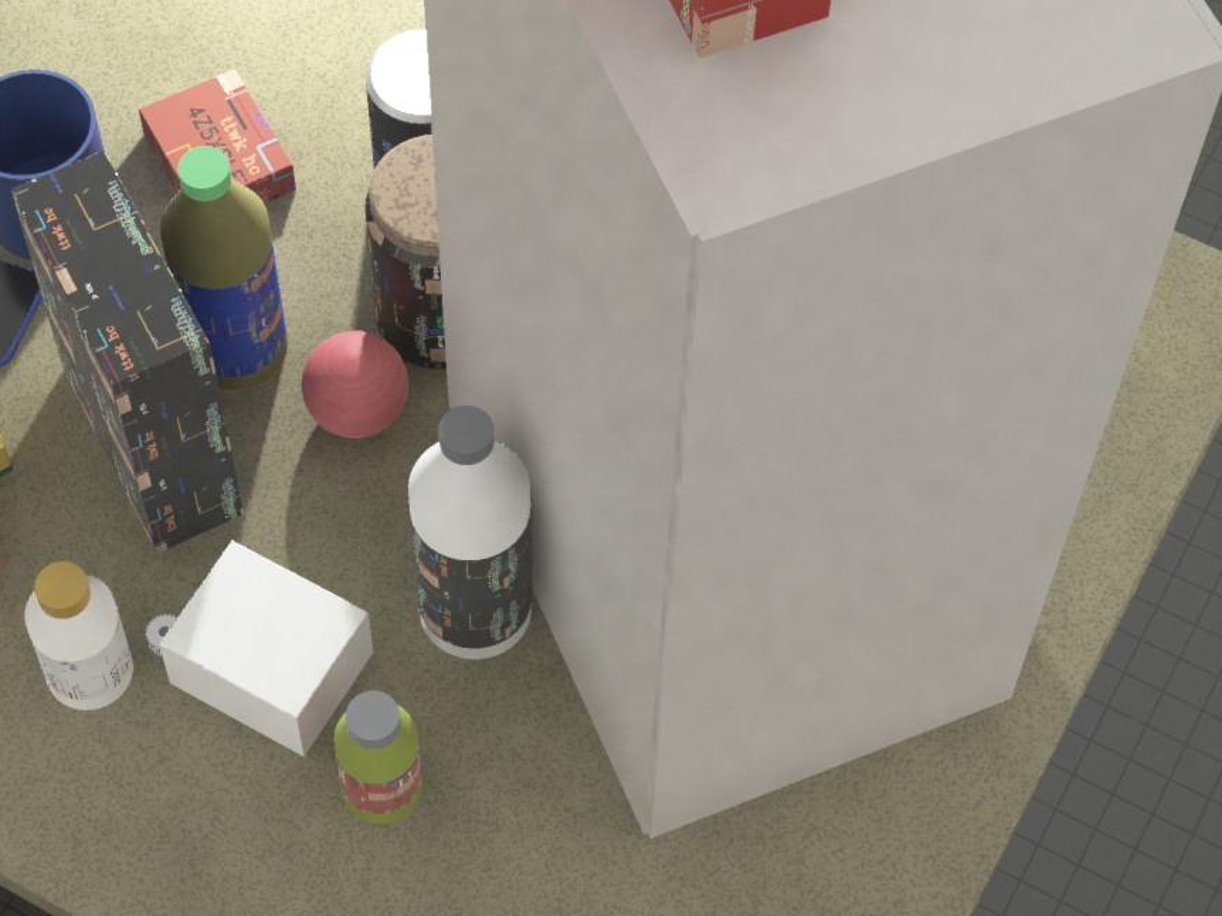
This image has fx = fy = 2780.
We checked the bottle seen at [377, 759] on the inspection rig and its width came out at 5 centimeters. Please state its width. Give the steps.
Real span = 5.0 cm (from the question)
Answer: 5.0 cm
